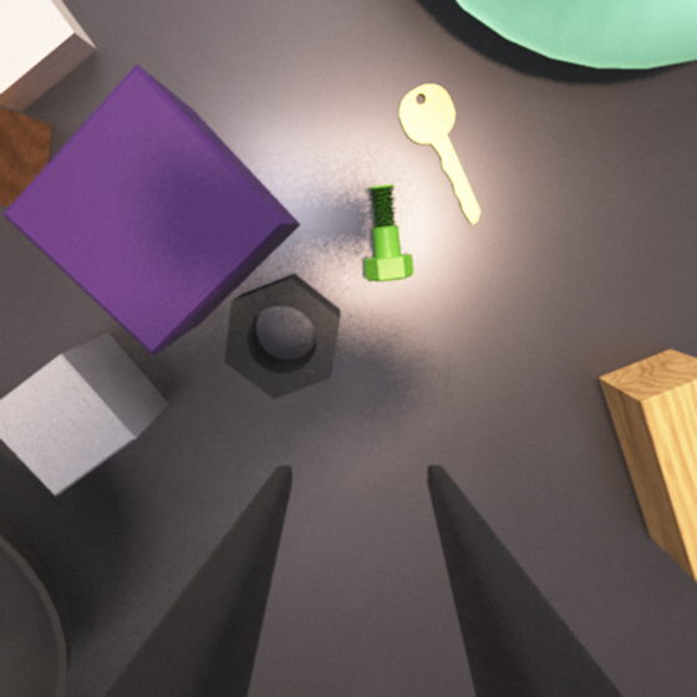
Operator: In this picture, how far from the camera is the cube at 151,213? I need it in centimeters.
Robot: Maybe 14 centimetres.
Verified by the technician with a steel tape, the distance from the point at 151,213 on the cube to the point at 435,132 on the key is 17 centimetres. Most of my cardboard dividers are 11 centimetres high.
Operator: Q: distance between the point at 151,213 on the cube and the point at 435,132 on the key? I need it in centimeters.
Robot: 17 centimetres
